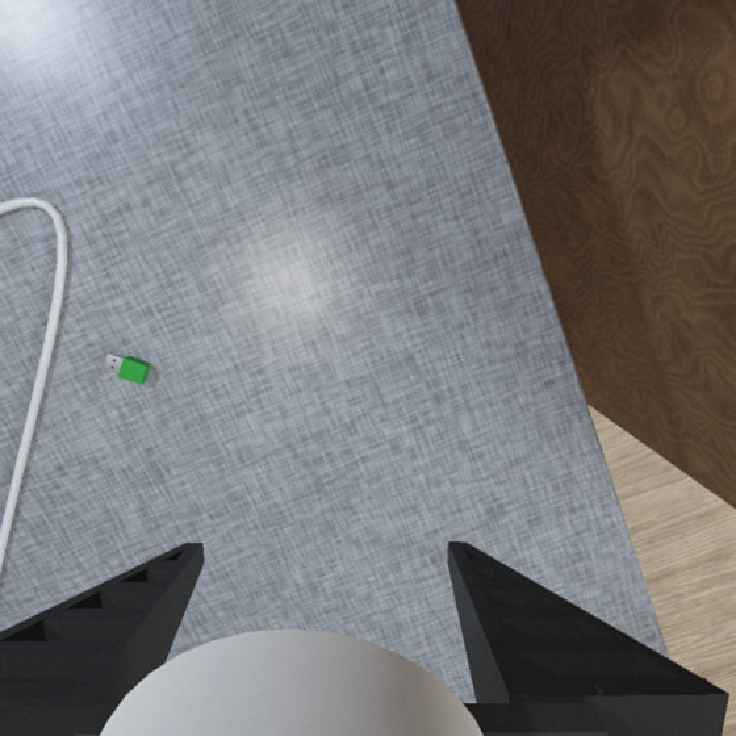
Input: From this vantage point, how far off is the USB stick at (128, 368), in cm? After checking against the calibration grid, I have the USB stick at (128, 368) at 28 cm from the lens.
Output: 28 cm
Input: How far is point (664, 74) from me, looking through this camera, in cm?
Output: 36.3 cm
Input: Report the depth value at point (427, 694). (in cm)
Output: 5 cm
